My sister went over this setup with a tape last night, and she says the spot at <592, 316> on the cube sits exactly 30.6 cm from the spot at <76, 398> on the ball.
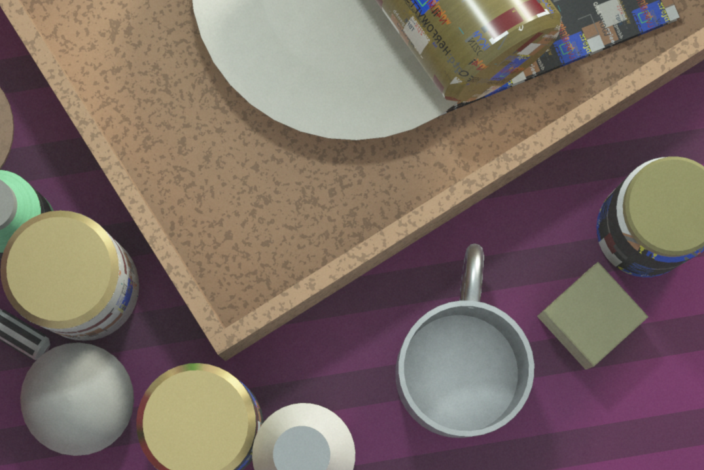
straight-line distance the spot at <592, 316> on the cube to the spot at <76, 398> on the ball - 30.6 cm
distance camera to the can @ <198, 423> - 114.2 cm
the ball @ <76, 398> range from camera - 119.8 cm
